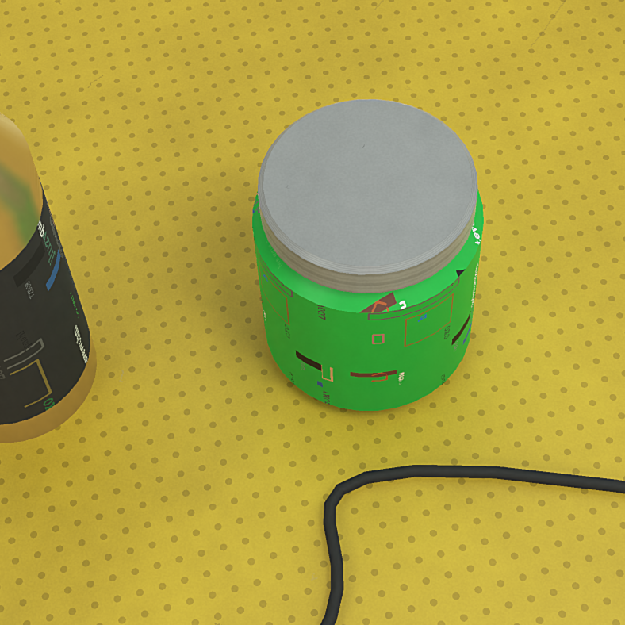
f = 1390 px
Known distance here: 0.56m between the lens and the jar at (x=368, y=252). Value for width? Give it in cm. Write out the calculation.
Depth ≈ 56.0 cm, as given
Edges: (256, 254), (479, 254)
Span in pixels = 479 − 256 = 223 px
Actual span = depth × span in pixels / focal length = 56.0 × 223 / 1390 = 9.0 cm
